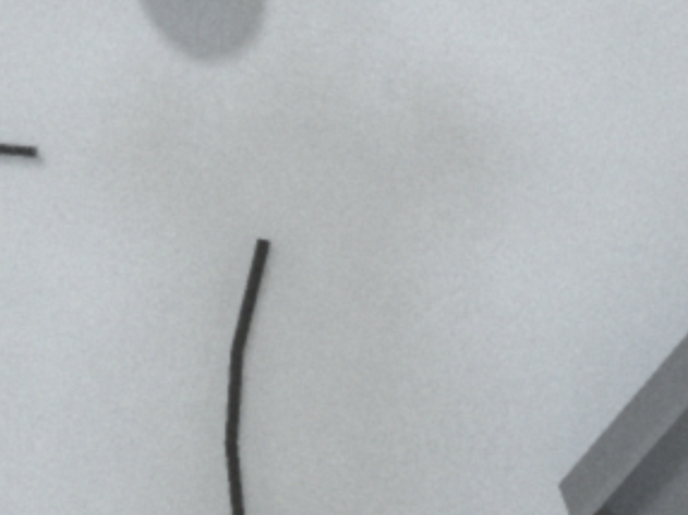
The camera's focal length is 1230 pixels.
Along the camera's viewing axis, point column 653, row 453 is 17.6 inches out.
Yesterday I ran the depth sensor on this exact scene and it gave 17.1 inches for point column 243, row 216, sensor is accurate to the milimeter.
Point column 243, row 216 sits 17.1 inches from the camera.
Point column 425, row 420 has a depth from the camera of 17.7 inches.
